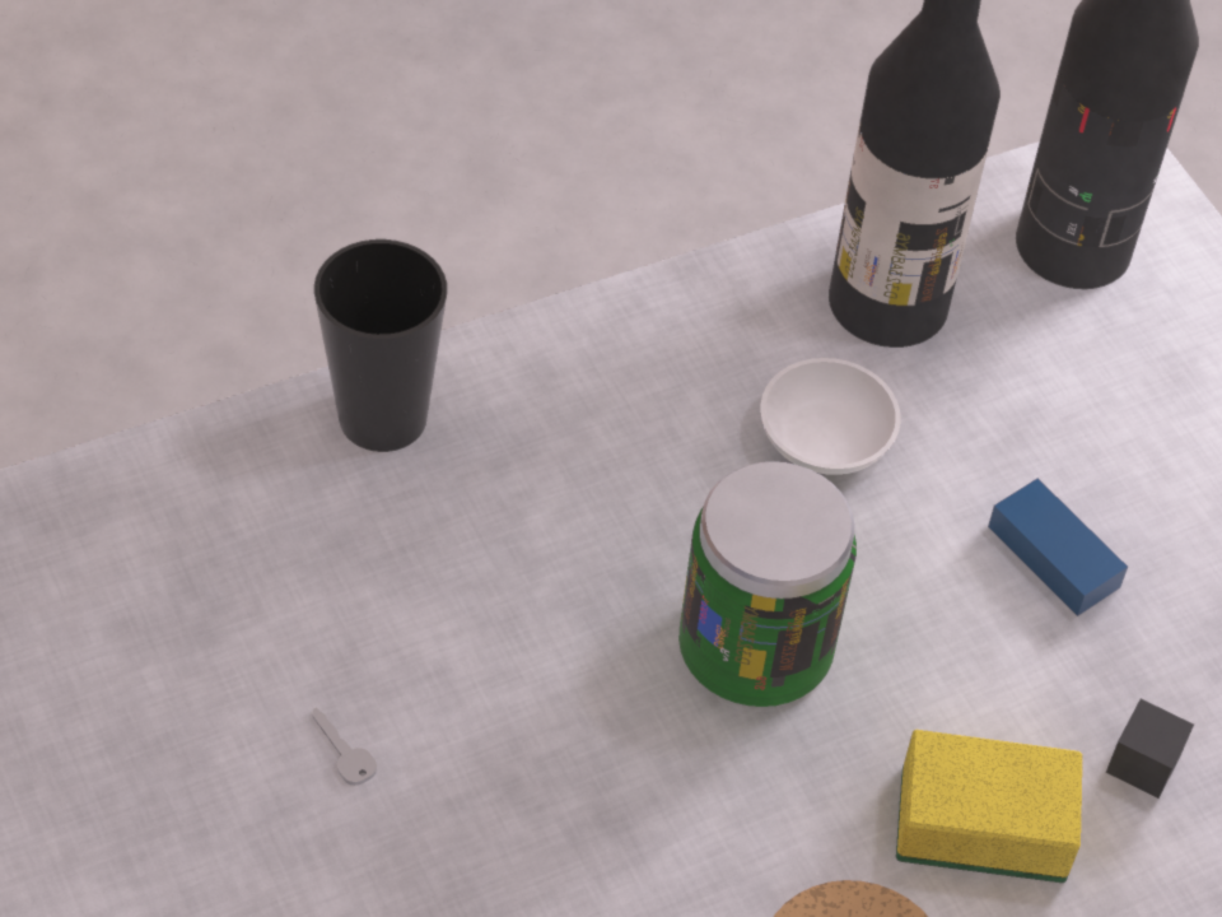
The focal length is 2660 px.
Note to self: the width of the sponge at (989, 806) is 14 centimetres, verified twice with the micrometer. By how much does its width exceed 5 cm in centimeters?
9 cm
